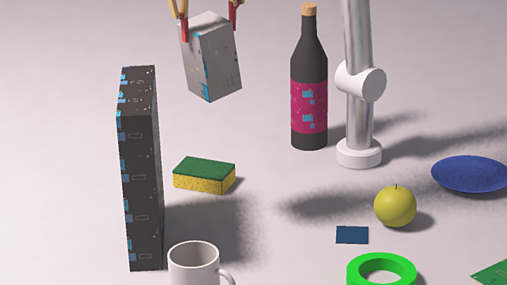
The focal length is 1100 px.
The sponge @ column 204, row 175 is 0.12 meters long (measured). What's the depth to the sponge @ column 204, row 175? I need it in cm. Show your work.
Physical size ≈ 12.0 cm, as given
Endpoints: (172, 170), (234, 180)
Size in pixels = sqrt((234 - 172)^2 + (180 - 170)^2) = 63 px
Depth = focal length * physical size / size in pixels = 1100 * 12.0 / 63 = 209.5 cm
